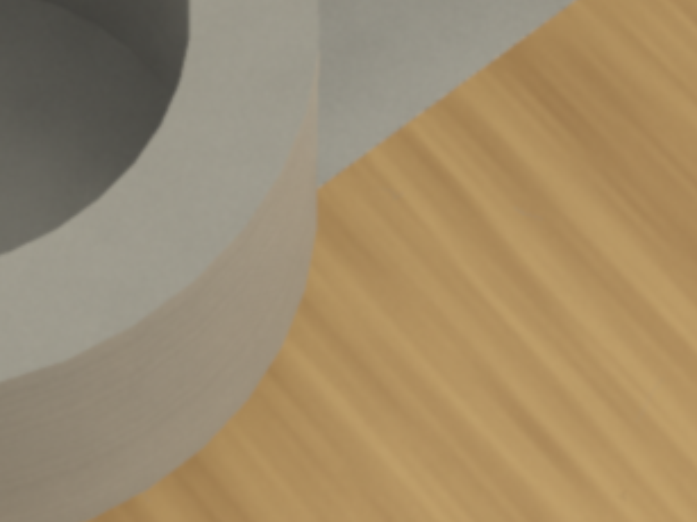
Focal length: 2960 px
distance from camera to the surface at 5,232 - 42.4 cm
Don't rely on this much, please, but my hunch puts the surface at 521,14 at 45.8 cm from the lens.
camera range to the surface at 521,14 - 44.3 cm
